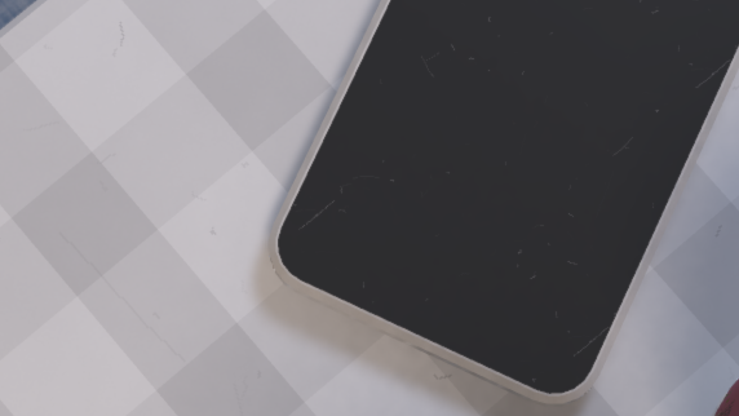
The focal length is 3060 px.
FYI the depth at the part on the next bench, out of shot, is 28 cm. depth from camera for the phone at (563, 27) 66.1 cm
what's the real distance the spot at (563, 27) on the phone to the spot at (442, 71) 2.8 cm
